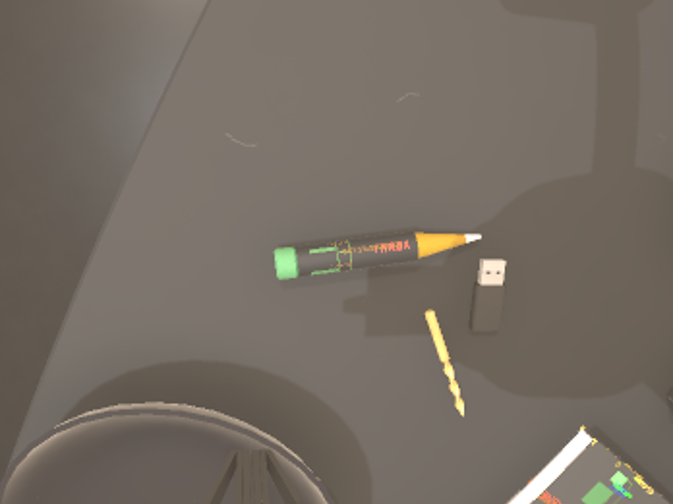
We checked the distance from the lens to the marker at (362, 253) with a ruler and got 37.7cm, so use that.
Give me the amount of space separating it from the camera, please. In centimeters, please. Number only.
37.7
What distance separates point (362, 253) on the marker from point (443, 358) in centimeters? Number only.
10.3
